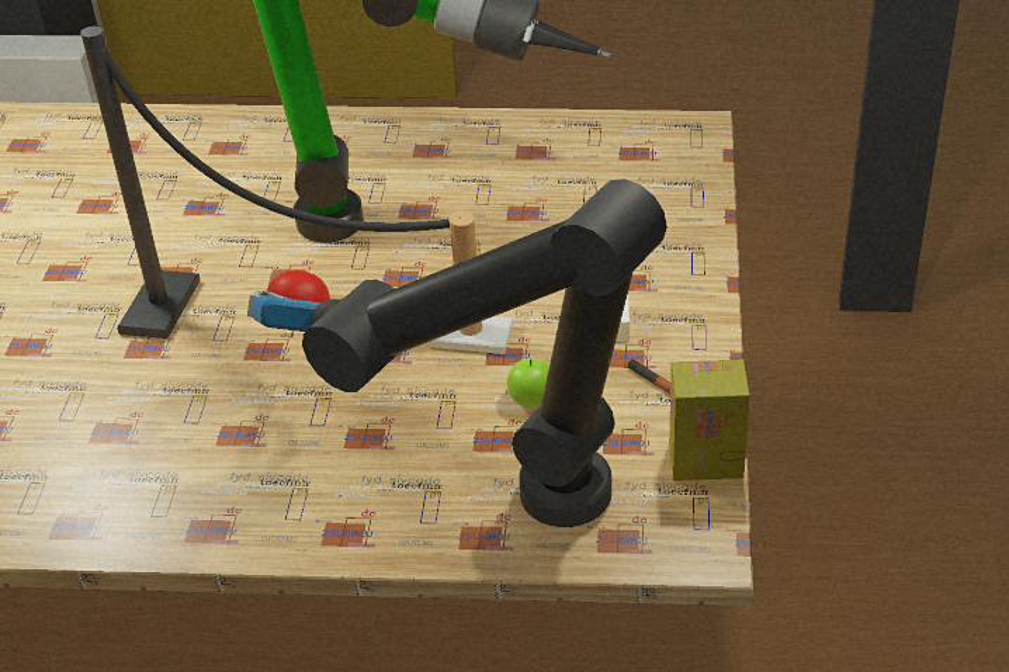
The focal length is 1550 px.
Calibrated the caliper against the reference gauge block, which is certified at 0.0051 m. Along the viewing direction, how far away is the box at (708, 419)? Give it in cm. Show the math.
True size: about 8.4 cm
Edges: (671, 420), (746, 420)
Size in the image = 746 - 671 = 75 px
Distance = focal length * true size / size in the image = 1550 * 8.4 / 75 = 173.6 cm
